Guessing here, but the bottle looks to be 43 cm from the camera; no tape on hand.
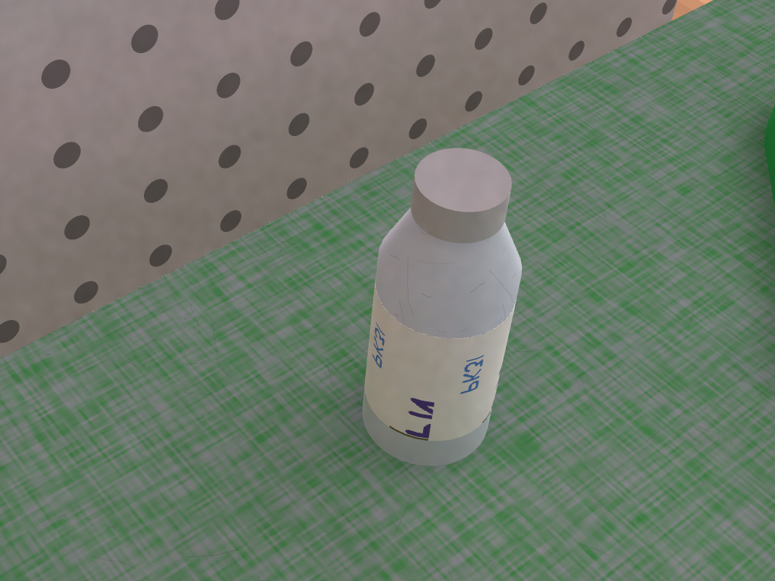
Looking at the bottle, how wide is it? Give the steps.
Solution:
Depth ~ 40.9 cm
Opposite edges: (374, 292), (511, 321)
Span in pixels = sqrt((511 - 374)**2 + (321 - 292)**2) = 140 px
Focal length ~ 1250 px
True span = depth * span in pixels / focal length = 40.9 * 140 / 1250 = 4.6 cm
